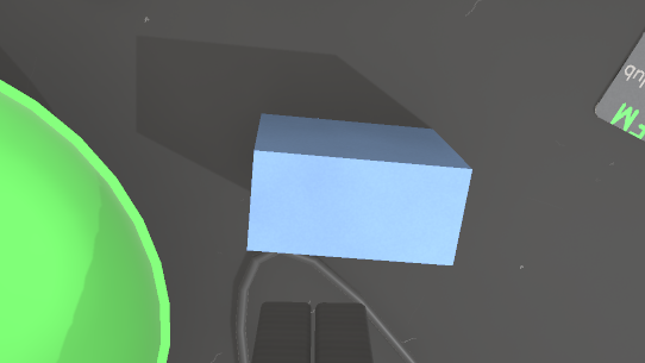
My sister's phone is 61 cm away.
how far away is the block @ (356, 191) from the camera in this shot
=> 16.3 cm
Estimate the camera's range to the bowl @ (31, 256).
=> 21 cm
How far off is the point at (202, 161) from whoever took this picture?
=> 20.6 cm
